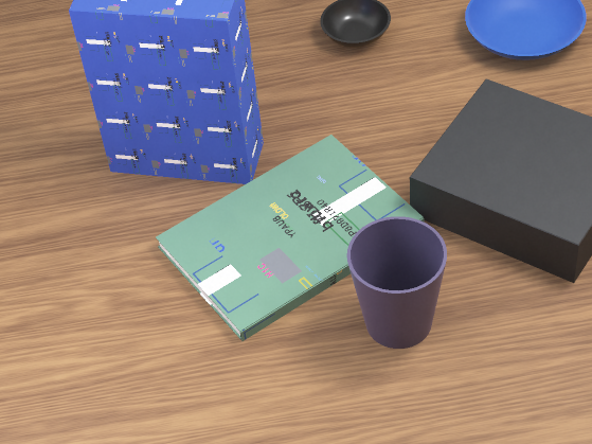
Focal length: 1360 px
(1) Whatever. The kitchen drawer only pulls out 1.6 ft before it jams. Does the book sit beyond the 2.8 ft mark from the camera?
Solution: yes
